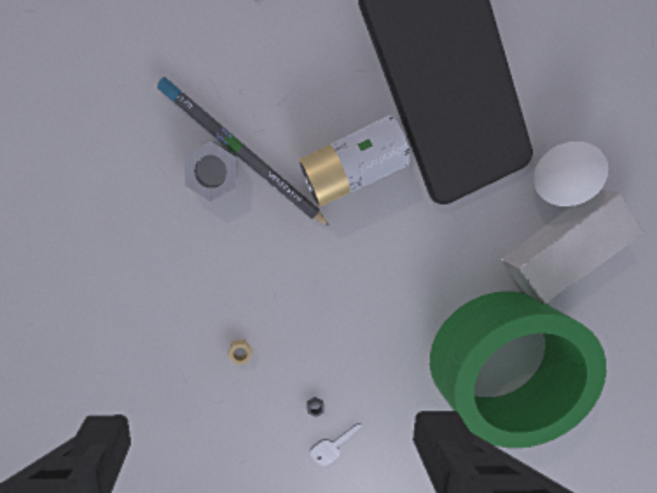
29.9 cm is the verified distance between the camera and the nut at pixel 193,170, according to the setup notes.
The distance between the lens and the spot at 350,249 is 34.6 cm.
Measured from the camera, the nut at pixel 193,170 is 29.9 cm away.
